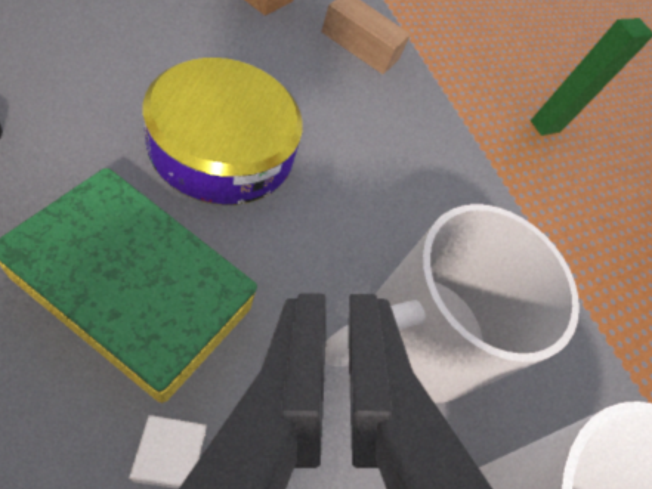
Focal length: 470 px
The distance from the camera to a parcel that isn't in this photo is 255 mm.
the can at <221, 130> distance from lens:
249 mm
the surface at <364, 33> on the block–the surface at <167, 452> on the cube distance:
297 mm
